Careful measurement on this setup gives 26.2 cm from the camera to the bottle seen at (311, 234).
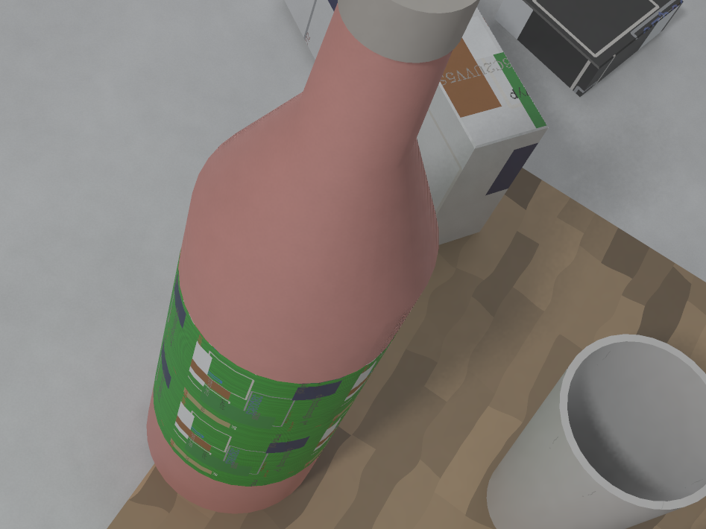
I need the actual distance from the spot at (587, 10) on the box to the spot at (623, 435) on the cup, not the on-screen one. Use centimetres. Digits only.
22.6

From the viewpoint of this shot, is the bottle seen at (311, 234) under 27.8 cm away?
yes

